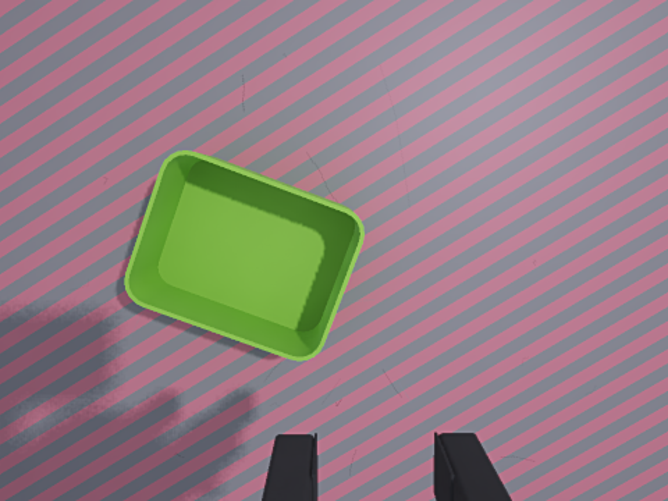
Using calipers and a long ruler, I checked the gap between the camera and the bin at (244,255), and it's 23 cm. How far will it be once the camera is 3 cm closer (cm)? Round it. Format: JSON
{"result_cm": 20}
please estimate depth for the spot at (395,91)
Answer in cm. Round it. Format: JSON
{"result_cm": 22}
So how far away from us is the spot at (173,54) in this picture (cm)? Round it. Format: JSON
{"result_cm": 22}
